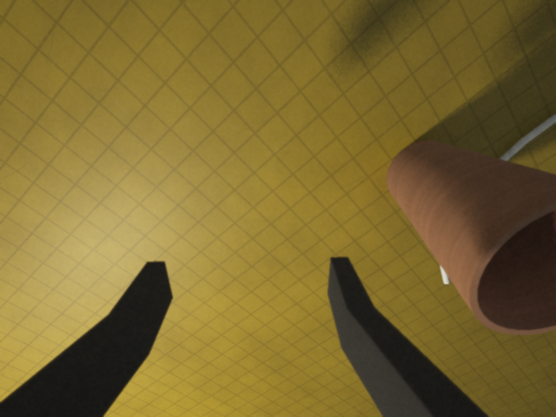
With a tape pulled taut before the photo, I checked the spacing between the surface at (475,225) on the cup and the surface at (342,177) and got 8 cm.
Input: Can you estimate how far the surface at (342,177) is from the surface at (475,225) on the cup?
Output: 8 cm
